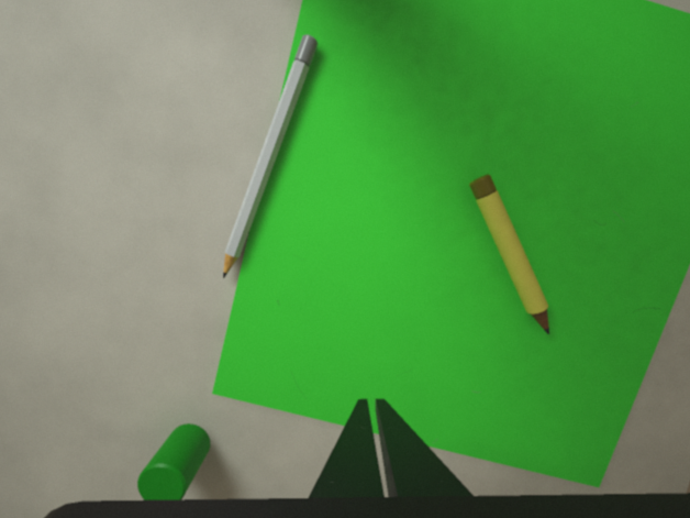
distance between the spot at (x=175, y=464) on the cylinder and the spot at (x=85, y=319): 4.3 in
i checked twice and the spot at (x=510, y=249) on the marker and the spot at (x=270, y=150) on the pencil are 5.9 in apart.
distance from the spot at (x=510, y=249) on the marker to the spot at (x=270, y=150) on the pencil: 5.9 in
